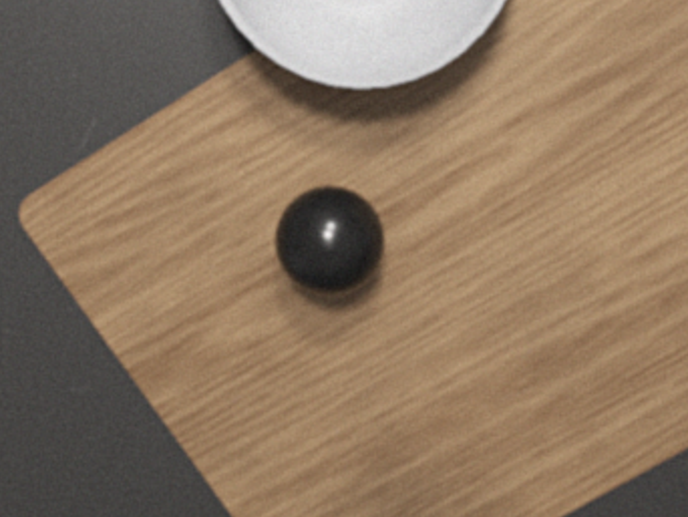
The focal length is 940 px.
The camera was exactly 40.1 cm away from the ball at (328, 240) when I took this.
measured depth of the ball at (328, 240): 40.1 cm
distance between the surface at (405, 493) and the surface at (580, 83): 22.3 cm
